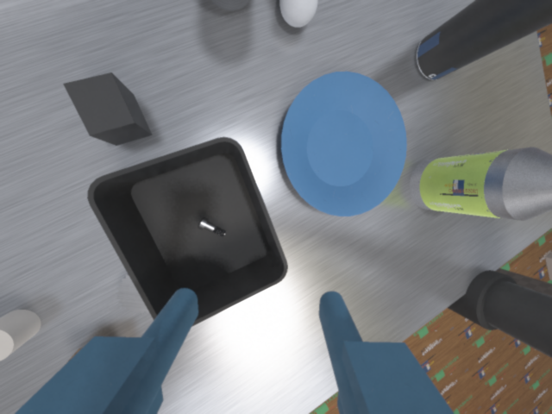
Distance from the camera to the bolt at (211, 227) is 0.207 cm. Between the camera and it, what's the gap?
It looks closer to 0.207 metres, so I'd double-check that 0.207 cm.
